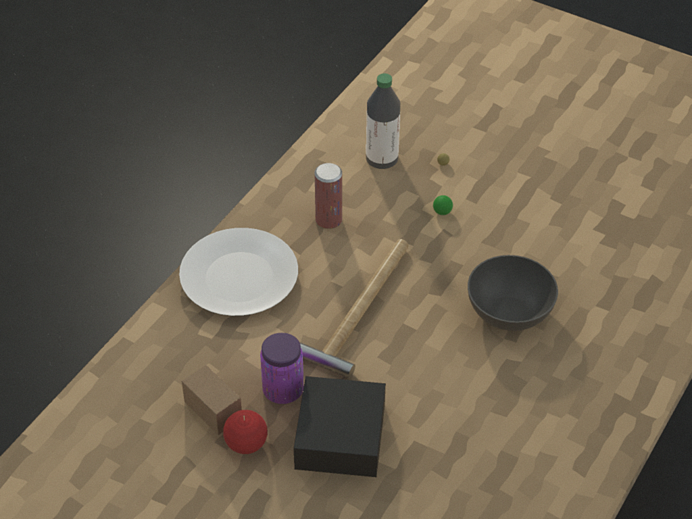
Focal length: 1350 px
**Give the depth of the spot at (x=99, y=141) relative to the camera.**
About 3.75 metres

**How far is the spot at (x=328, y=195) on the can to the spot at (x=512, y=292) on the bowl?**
About 0.39 metres

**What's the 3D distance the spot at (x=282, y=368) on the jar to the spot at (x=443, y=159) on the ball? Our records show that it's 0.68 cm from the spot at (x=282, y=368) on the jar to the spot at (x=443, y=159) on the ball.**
0.68 cm can't be right. It looks like about 0.68 metres.

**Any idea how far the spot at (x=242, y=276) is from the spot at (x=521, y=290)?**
About 0.53 metres

